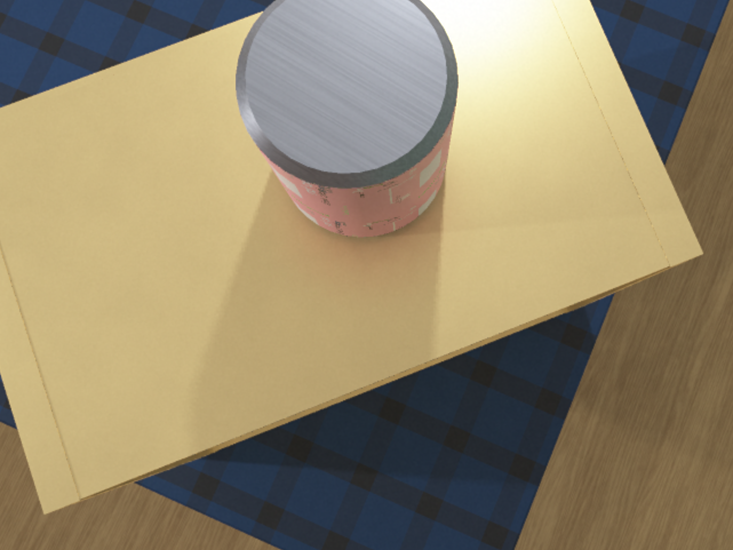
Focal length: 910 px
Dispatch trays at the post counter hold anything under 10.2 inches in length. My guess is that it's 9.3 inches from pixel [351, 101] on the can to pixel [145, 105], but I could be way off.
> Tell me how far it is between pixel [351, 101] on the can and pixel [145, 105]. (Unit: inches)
6
